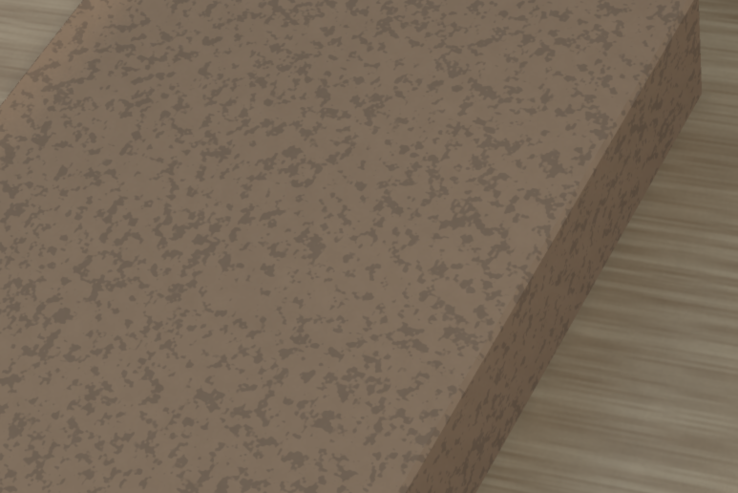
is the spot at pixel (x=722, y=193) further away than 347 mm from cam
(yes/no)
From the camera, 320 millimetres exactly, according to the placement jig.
no
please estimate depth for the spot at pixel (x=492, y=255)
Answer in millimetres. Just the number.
288
